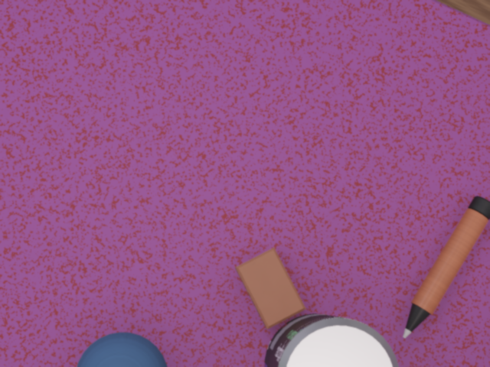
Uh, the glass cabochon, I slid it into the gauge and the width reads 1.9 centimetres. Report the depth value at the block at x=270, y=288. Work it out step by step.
Physical size ~ 2.8 cm
Edges: (250, 298), (290, 278)
Apparent size = sqrt((290 - 250)**2 + (298 - 278)**2) = 45 px
Focal length ~ 1090 px
Distance from the camera = focal length * physical size / apparent size = 1090 * 2.8 / 45 = 67.8 cm
